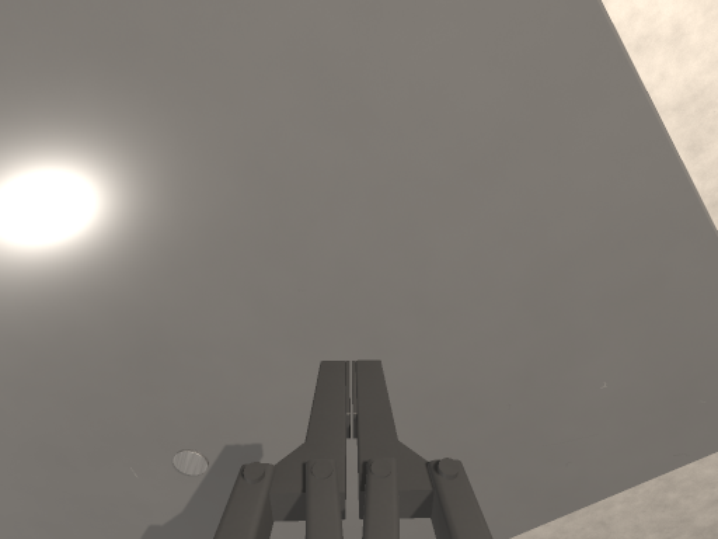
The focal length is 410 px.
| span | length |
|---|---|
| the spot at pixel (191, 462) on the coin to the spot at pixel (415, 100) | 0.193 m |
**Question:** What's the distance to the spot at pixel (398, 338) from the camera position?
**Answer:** 0.167 m

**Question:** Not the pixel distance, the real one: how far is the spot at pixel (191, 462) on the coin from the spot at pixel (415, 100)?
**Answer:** 0.193 m

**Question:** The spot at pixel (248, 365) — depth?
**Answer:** 0.176 m

